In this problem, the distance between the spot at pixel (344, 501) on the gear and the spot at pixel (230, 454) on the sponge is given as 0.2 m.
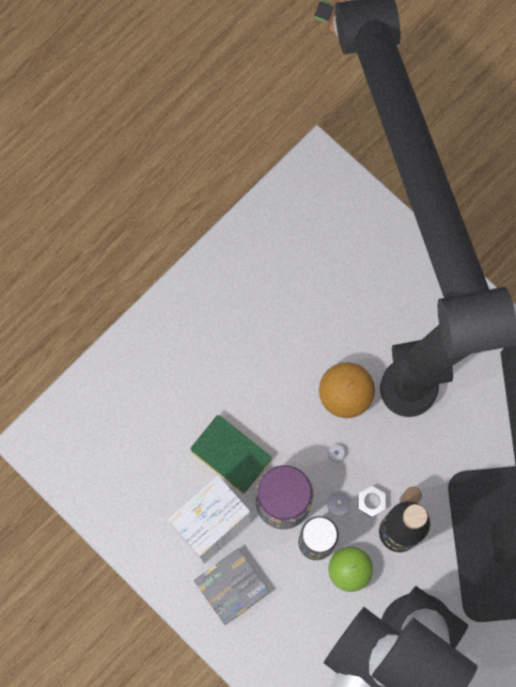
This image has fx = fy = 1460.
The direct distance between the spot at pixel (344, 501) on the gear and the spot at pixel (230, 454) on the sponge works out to 0.2 m.
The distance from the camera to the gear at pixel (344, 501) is 2.4 m.
